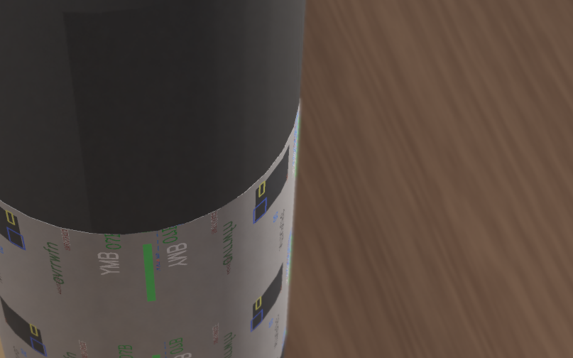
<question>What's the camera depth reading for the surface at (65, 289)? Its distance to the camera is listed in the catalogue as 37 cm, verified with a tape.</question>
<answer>37 cm</answer>
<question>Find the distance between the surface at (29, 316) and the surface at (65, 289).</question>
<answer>2.7 cm</answer>
